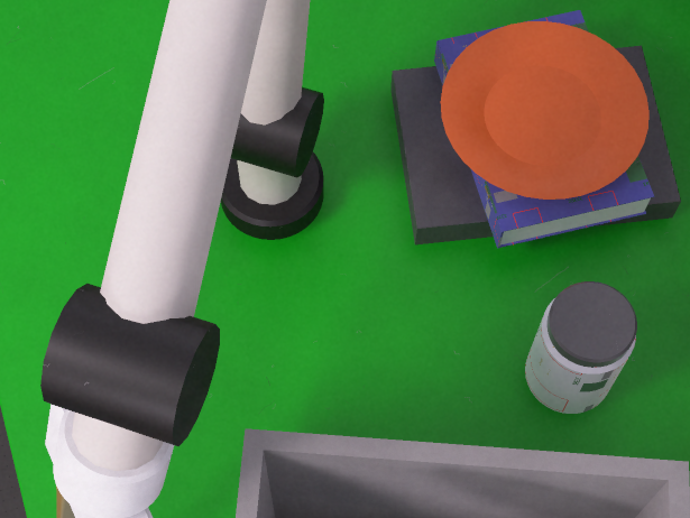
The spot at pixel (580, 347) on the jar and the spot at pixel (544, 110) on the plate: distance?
roughly 0.252 m
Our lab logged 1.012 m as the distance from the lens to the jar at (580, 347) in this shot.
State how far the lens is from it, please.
1.012 m
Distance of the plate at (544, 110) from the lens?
roughly 1.164 m
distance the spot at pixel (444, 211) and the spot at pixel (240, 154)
roughly 0.202 m
